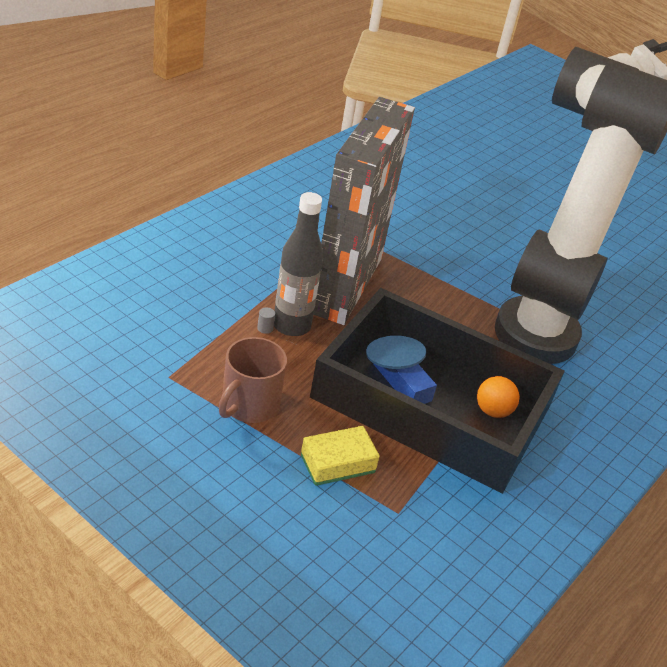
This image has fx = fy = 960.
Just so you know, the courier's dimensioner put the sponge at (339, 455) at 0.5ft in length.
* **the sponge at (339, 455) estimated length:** 0.5ft
